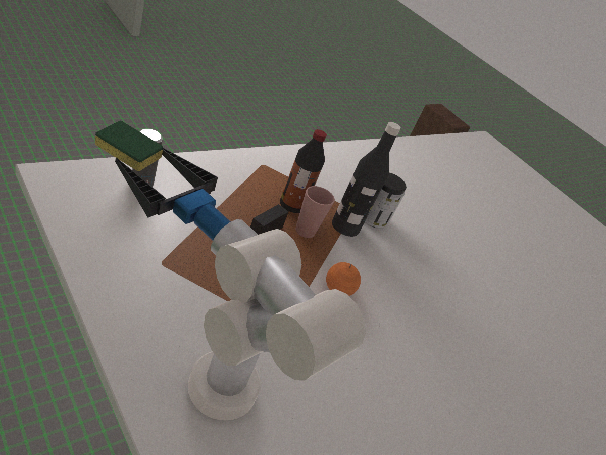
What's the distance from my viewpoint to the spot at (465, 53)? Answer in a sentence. It's 228.1 inches away.
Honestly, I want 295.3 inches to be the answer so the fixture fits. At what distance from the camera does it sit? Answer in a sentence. It's about 228.1 inches away.
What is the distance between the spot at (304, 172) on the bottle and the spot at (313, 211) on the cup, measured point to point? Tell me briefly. Close to 4.1 inches.
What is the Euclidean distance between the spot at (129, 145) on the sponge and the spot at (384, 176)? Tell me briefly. roughly 23.3 inches
